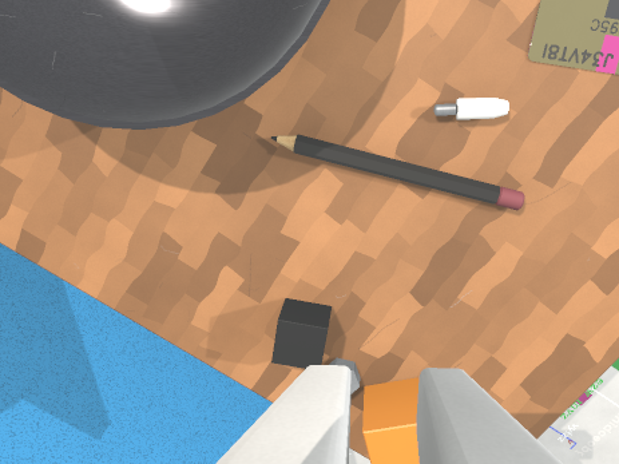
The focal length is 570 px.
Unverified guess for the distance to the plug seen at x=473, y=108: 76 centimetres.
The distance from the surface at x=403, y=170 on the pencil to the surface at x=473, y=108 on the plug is 4.5 centimetres.
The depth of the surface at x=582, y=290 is 30.6 centimetres.
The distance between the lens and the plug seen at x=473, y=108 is 27.2 centimetres.
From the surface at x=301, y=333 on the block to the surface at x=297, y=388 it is 21 centimetres.
